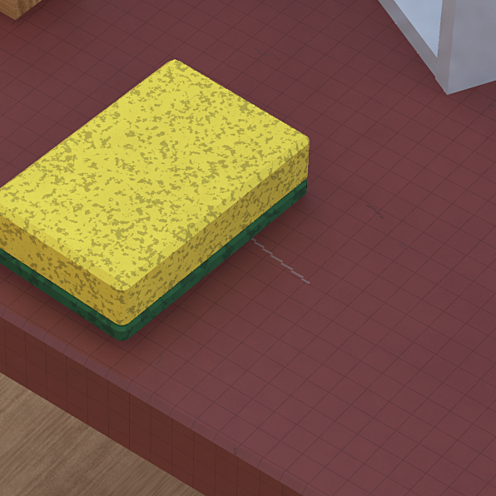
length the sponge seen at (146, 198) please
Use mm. Around 92 millimetres.
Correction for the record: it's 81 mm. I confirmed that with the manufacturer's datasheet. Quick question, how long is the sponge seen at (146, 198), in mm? 81 millimetres.
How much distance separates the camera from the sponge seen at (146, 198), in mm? Around 833 millimetres.
